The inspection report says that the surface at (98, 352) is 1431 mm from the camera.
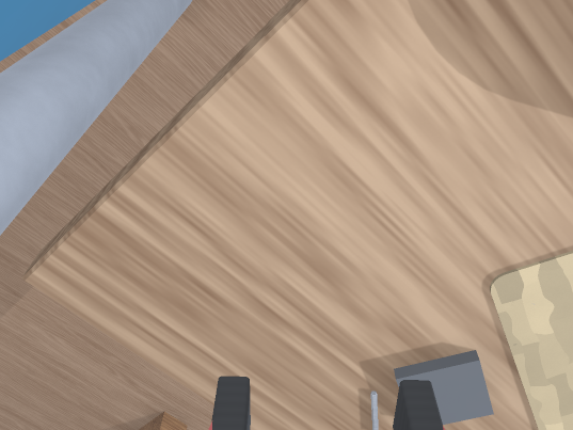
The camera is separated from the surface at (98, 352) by 1431 mm.
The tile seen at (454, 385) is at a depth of 294 mm.
